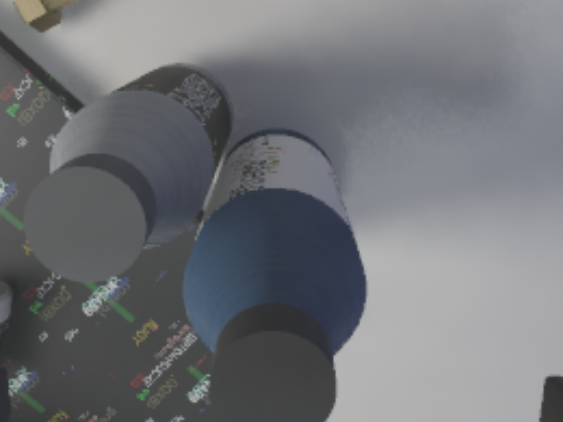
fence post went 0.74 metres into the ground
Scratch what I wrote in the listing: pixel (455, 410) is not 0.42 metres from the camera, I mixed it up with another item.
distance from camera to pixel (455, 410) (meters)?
0.34 metres or so.
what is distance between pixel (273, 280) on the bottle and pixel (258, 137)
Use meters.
Straight line: 0.12 metres.
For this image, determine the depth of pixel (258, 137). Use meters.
Close to 0.27 metres.
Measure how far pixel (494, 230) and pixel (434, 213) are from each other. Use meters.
I get 0.03 metres.
